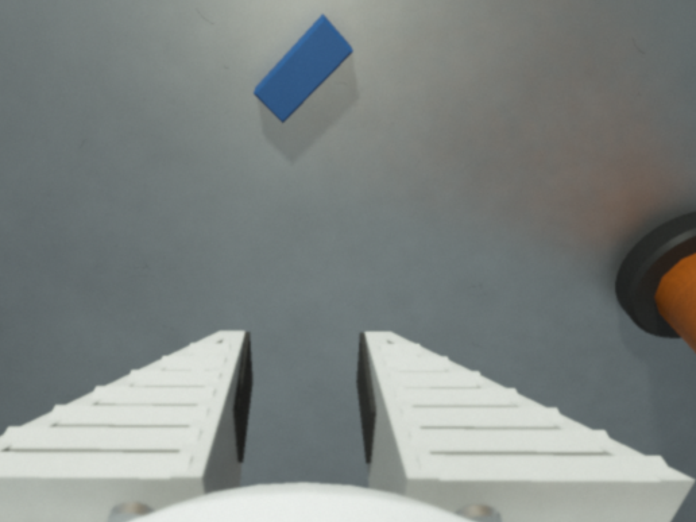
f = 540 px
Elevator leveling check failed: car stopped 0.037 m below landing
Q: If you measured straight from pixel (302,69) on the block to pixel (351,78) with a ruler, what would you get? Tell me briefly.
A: 0.033 m or so.
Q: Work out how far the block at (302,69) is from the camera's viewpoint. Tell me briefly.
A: Maybe 0.289 m.
